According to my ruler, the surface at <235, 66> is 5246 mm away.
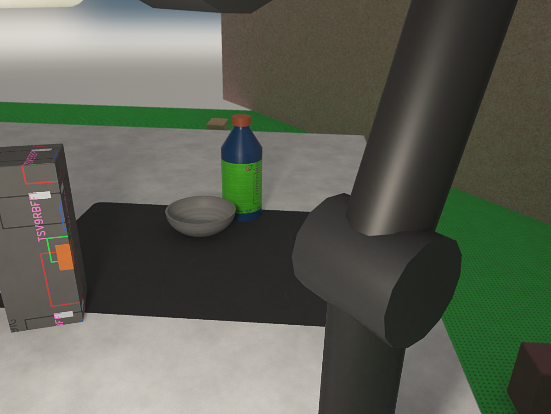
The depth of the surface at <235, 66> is 5246 mm.
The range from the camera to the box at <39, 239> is 487 mm.
